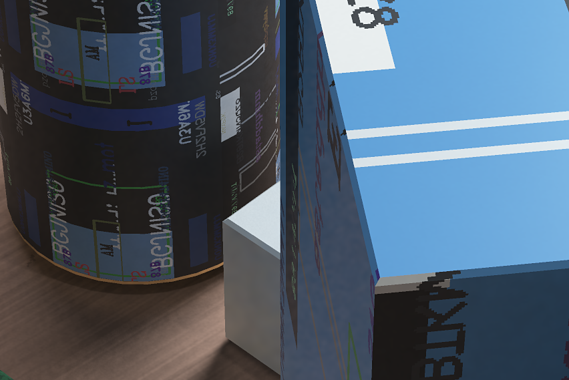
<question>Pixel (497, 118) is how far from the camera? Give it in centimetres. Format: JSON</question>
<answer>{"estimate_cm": 32.2}</answer>
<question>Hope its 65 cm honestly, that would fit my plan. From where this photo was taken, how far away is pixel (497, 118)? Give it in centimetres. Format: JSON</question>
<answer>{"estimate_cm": 32.2}</answer>
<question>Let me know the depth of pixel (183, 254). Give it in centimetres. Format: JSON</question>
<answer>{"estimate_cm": 51}</answer>
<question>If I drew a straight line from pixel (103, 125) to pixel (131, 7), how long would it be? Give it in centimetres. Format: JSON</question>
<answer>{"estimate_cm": 3.3}</answer>
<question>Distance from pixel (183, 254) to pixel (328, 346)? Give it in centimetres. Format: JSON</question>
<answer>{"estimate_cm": 15.4}</answer>
